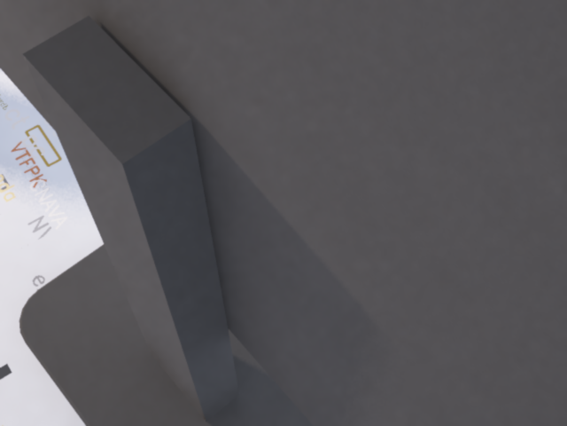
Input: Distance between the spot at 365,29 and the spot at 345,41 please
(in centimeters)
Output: about 0.8 centimetres
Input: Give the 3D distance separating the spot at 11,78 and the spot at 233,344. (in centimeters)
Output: about 20.5 centimetres
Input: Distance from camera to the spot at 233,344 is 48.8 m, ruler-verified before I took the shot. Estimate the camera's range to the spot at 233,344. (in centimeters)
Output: 48.8 m can't be right. It looks like about 48.8 centimetres.
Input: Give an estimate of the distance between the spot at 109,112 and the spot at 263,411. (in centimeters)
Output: about 27.3 centimetres
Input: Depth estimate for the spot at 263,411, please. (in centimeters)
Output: about 46.7 centimetres
